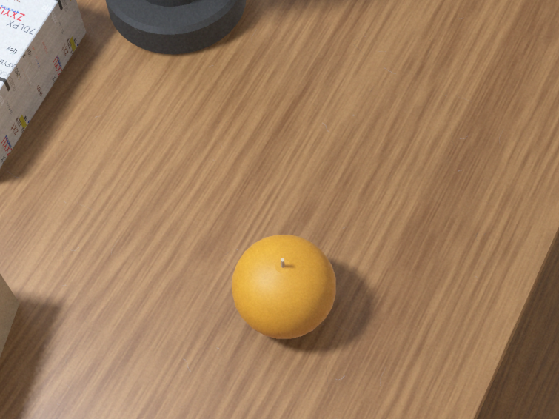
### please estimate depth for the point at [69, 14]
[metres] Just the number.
0.842

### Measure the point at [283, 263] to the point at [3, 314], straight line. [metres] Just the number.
0.212

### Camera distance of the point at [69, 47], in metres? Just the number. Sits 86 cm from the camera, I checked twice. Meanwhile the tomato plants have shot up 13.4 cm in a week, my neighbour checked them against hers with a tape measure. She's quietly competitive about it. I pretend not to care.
0.86

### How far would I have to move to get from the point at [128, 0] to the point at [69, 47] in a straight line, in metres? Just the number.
0.065

